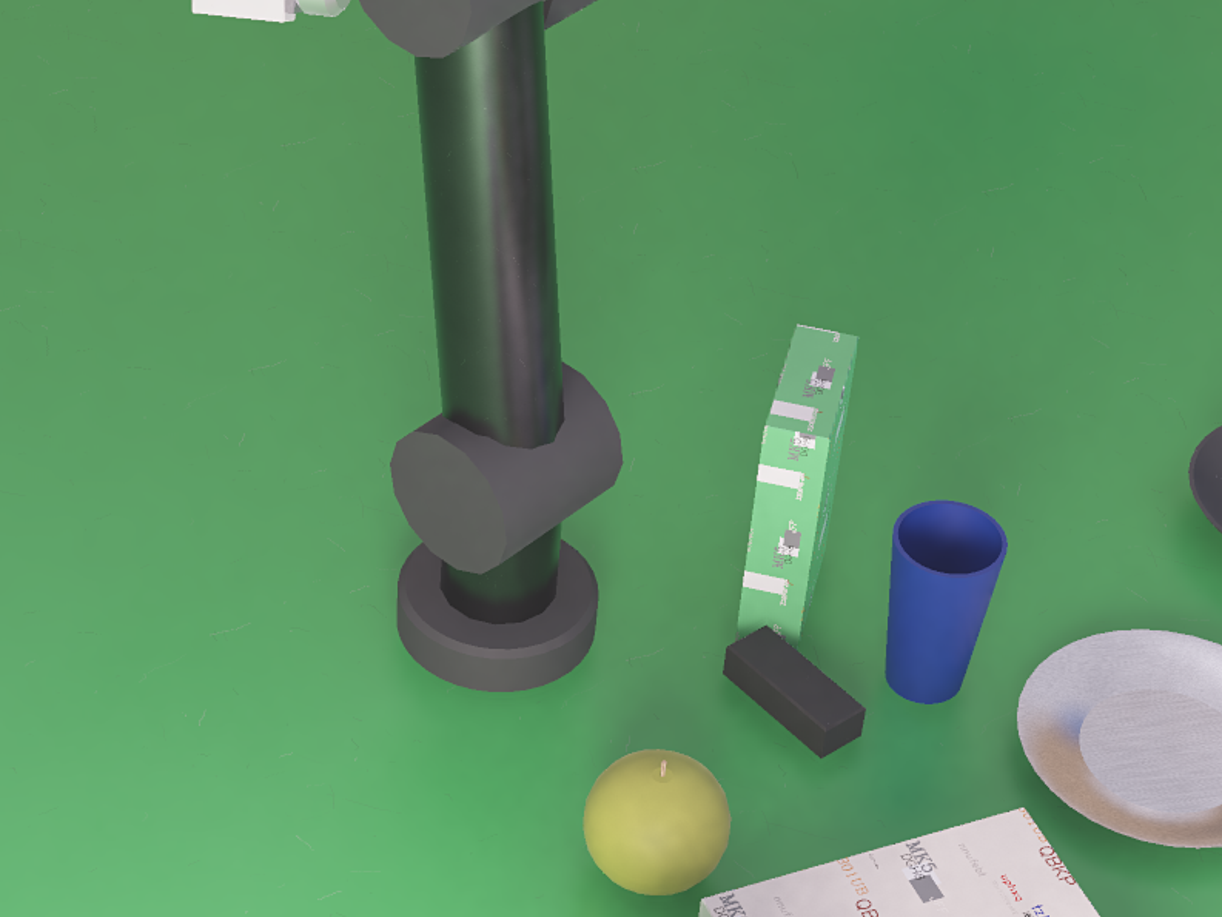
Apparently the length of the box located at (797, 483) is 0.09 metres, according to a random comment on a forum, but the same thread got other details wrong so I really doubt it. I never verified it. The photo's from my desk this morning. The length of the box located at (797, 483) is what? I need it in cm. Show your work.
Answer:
Distance from the camera ≈ 195.6 cm
Edges: (772, 629), (820, 329)
Span in pixels = √((820 − 772)² + (629 − 329)²) = 304 px
Focal length ≈ 3350 px
Physical span = distance from the camera × span in pixels ÷ focal length = 195.6 × 304 ÷ 3350 = 17.7 cm
